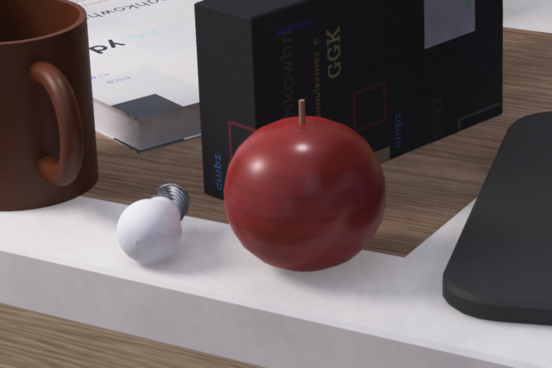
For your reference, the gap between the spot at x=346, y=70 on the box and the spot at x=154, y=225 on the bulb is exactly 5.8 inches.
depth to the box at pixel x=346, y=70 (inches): 41.6
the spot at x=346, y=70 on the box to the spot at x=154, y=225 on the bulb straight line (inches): 5.8
